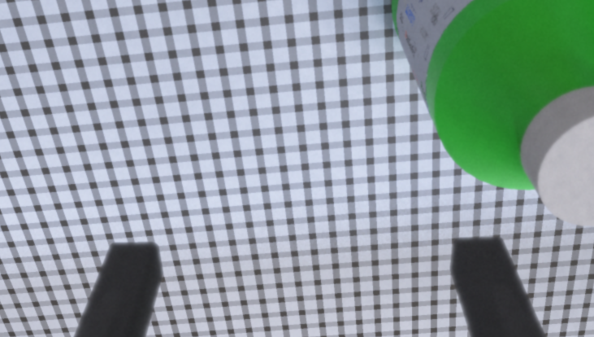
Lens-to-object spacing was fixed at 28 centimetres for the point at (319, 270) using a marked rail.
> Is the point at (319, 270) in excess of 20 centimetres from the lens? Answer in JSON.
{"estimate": true}
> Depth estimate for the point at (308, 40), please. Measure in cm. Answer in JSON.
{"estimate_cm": 23}
